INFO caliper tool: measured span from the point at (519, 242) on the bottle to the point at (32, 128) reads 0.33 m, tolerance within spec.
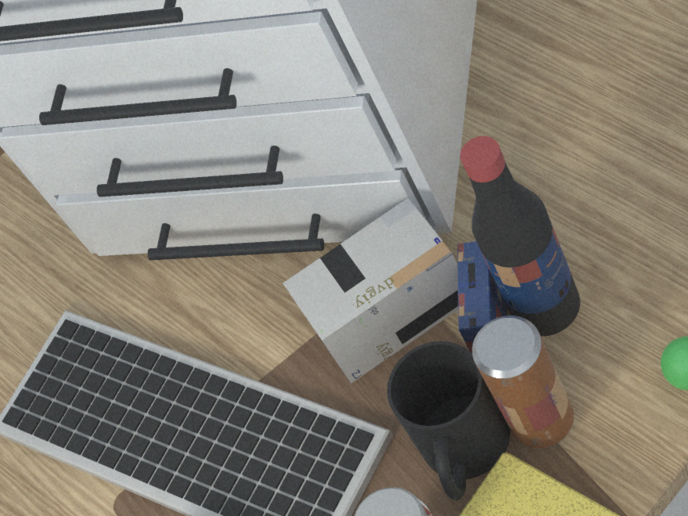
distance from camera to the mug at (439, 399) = 1.03 m
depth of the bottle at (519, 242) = 0.96 m
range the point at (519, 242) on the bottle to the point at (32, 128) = 0.33 m
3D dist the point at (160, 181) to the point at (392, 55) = 0.17 m
